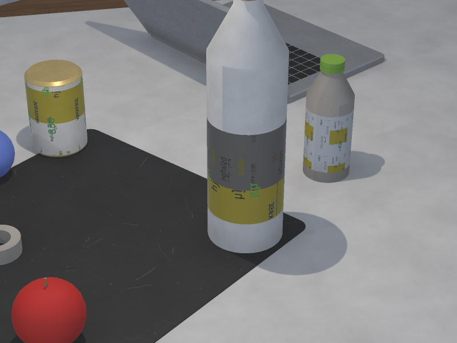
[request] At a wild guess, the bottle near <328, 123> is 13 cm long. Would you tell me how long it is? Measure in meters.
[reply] ~0.17m.
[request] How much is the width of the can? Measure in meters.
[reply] ~0.07m.
